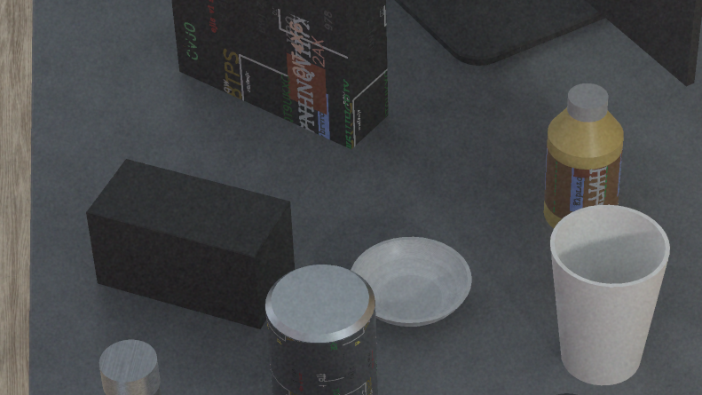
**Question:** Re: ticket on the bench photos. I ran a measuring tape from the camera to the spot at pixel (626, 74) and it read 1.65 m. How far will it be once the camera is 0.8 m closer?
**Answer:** 0.85 m

